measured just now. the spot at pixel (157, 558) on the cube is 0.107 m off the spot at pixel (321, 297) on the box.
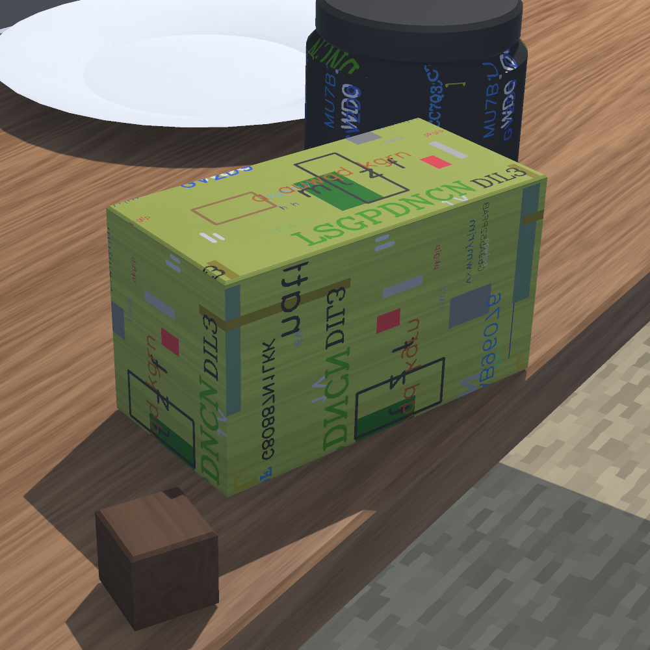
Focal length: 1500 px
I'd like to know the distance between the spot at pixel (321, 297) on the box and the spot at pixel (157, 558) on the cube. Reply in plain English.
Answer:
In the real scene, the spot at pixel (321, 297) on the box and the spot at pixel (157, 558) on the cube are separated by 0.107 m, point to point.
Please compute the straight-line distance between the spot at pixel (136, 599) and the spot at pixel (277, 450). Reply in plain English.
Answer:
A string stretched from the spot at pixel (136, 599) to the spot at pixel (277, 450) would measure 0.089 m.
